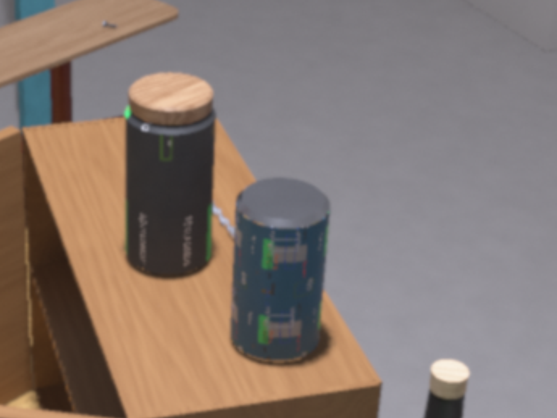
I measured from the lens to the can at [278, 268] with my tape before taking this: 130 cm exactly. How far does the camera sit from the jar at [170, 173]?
140.8 cm
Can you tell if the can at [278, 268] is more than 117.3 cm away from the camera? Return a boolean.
True
